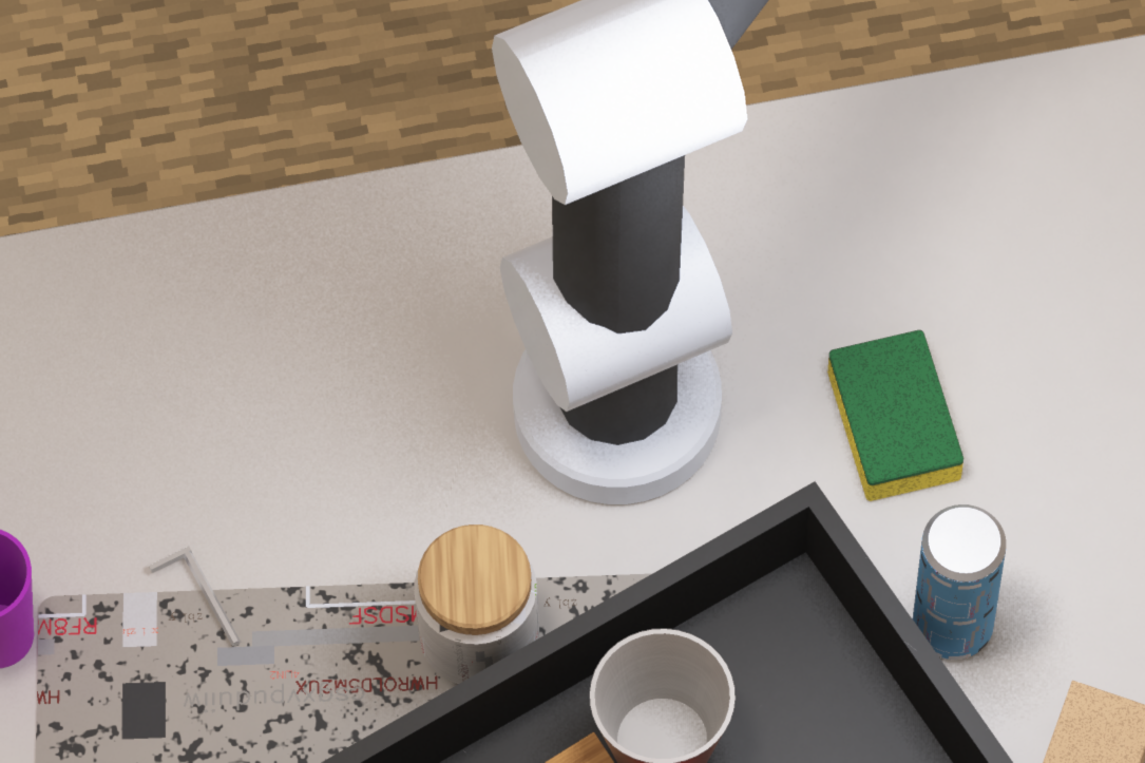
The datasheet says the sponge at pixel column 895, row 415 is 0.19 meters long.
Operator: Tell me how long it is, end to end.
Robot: 0.19 meters
